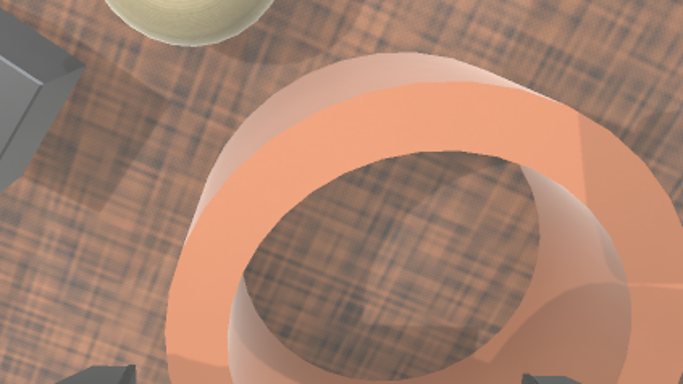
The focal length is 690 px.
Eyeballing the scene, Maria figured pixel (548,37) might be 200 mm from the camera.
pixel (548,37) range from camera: 164 mm
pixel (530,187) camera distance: 174 mm
